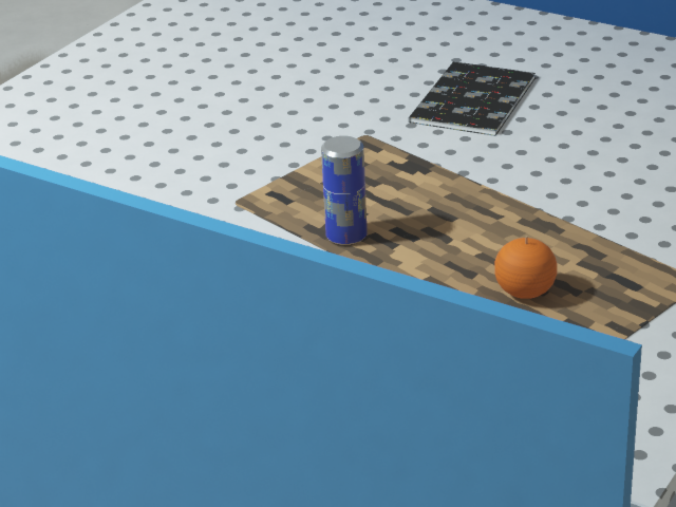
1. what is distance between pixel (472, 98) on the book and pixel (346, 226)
0.43 meters.
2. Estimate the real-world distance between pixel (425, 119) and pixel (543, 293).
0.48 meters.
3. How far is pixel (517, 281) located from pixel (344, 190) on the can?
0.25 meters.
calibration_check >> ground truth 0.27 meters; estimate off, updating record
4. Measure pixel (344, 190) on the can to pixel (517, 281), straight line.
0.27 meters.
